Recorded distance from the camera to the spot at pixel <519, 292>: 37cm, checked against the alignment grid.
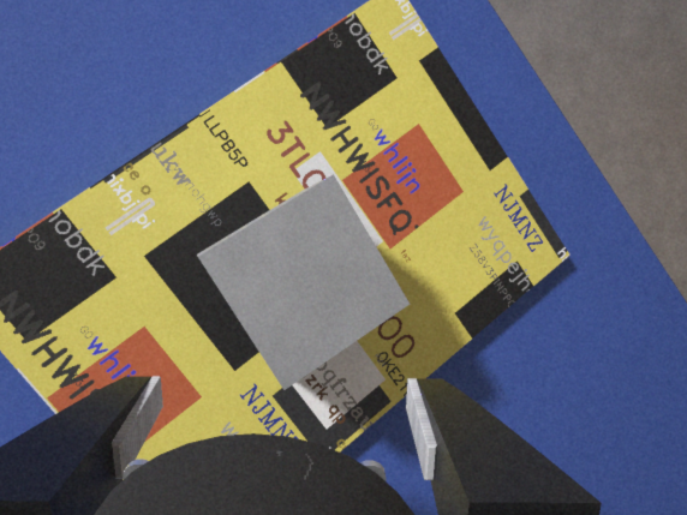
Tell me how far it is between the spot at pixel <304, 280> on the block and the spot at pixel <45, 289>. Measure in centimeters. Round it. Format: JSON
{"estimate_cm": 15}
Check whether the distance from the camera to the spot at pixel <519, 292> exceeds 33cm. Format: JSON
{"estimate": true}
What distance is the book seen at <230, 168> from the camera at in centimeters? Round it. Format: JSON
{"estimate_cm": 32}
